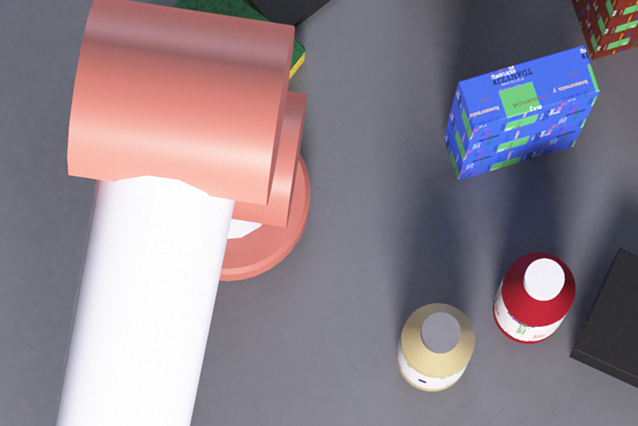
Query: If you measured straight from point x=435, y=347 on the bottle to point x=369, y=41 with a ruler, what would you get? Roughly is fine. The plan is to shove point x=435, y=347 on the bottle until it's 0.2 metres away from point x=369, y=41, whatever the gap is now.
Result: around 0.3 metres
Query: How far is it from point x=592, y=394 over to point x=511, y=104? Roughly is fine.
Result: around 0.3 metres
